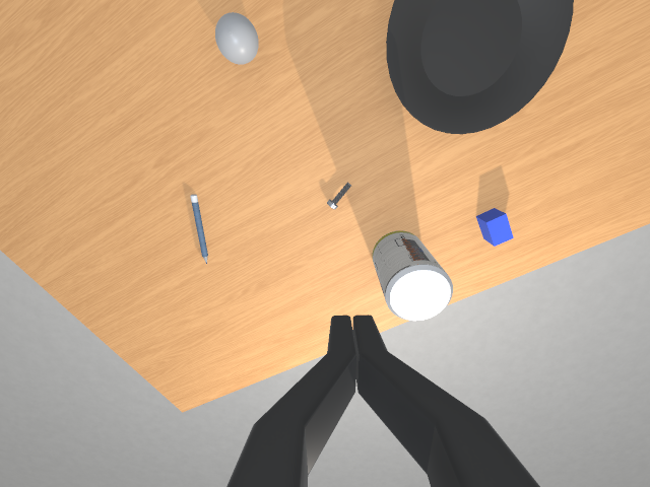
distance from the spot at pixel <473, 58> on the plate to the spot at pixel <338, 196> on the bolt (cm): 21.1
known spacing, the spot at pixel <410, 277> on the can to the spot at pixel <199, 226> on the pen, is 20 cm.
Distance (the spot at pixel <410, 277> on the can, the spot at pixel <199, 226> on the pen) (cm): 20
